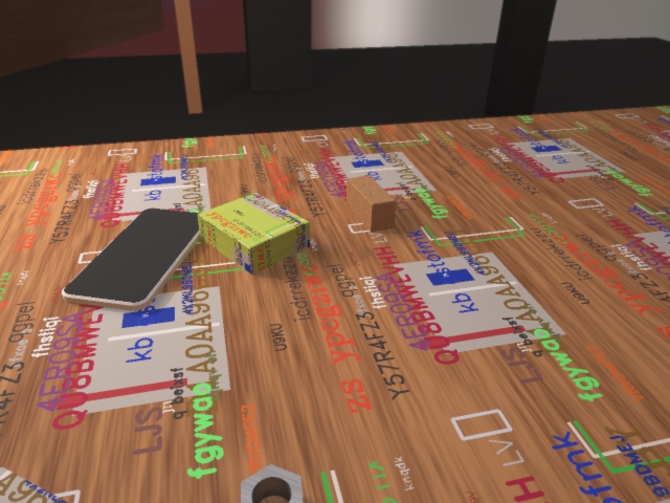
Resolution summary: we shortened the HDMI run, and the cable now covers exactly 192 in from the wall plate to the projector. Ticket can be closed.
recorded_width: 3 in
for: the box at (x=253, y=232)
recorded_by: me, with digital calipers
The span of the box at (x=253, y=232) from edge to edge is 3 in.
